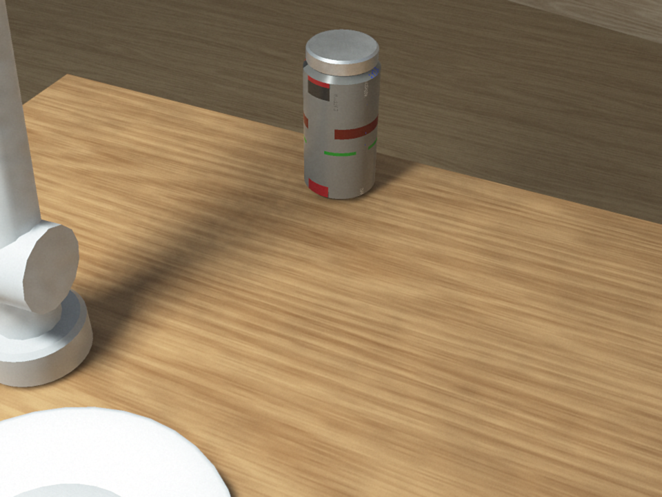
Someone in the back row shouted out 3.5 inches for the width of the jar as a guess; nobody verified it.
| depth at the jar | 28.8 inches |
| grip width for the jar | 2.6 inches |
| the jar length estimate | 6.1 inches |
